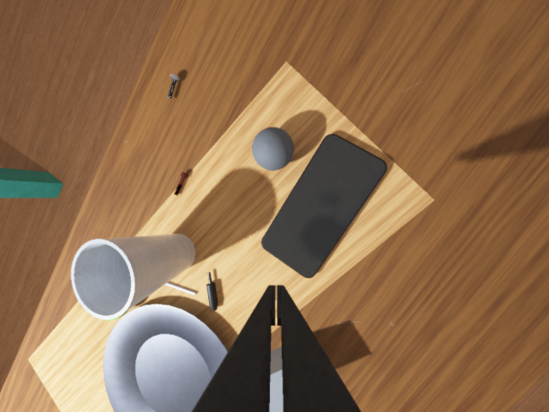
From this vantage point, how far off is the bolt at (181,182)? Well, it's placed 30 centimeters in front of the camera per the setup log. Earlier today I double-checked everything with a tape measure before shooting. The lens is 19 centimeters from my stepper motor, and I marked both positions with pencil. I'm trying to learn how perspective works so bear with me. 30 centimeters
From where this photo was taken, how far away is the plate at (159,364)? 32 centimeters
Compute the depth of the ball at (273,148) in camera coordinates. 22.7 centimeters
